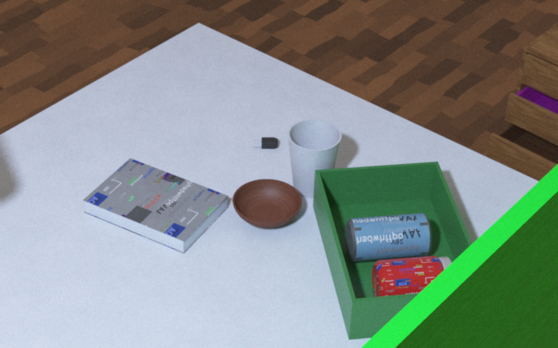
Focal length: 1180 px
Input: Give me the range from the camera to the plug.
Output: ~2.02 m
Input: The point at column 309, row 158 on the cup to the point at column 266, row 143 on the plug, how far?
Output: ~0.17 m
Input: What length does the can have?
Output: ~0.13 m
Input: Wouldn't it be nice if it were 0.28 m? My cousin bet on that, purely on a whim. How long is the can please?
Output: ~0.13 m
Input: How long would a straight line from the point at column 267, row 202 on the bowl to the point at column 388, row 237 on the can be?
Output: ~0.24 m
